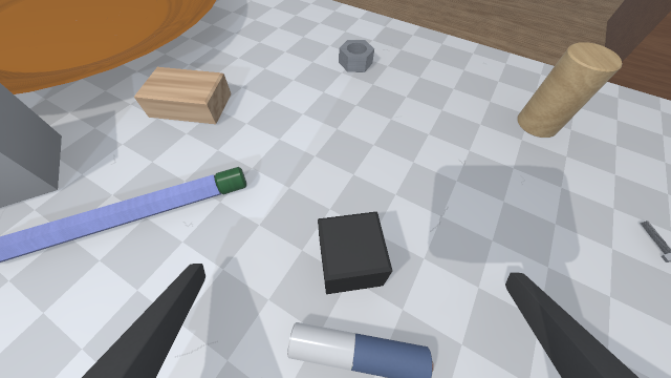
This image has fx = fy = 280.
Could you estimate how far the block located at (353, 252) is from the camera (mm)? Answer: 90 mm.
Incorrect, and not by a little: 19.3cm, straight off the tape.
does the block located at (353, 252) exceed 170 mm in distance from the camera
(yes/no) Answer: Yes.
